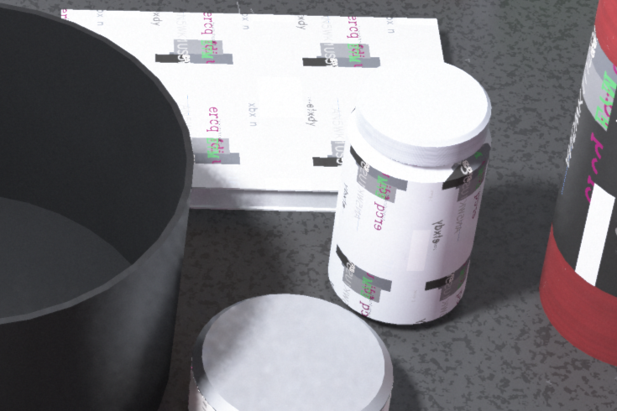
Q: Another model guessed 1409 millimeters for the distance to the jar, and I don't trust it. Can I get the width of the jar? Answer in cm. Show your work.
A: Distance from the camera ≈ 111.8 cm
Endpoints: (340, 181), (480, 200)
Apparent size = √((480 − 340)² + (200 − 181)²) = 141 px
Focal length ≈ 2590 px
Real size = distance from the camera × apparent size ÷ focal length = 111.8 × 141 ÷ 2590 = 6.1 cm
